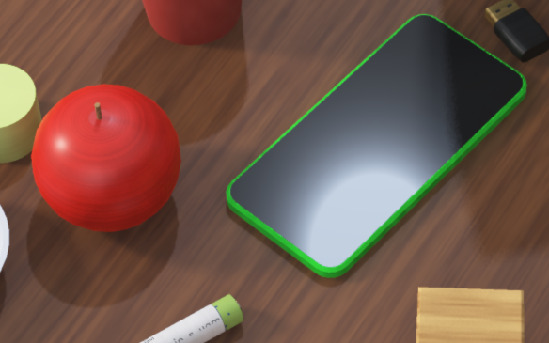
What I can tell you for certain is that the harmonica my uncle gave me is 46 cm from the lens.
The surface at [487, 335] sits 92.4 cm from the camera.
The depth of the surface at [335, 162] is 102.8 cm.
